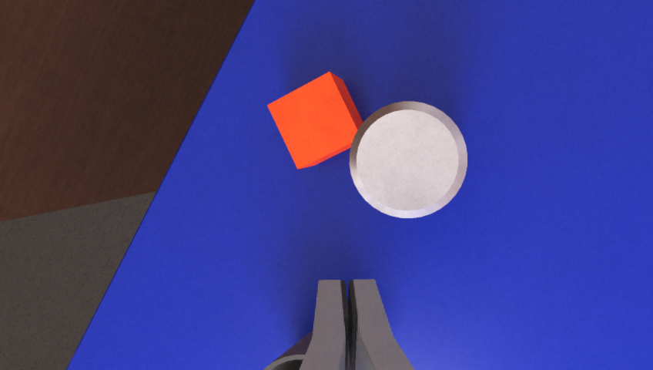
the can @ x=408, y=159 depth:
22 centimeters.
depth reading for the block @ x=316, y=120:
31.6 centimeters.
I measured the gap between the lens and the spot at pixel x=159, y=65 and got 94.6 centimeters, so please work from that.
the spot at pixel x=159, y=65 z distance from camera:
94.6 centimeters.
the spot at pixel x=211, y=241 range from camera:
39.1 centimeters.
